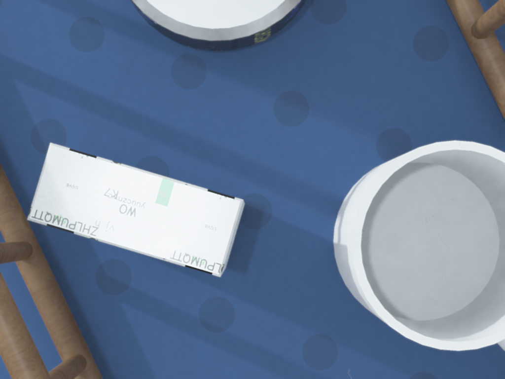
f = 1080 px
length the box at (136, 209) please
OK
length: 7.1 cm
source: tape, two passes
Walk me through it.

Physical size: about 7.1 cm (as stated)
Answer: 7.1 cm
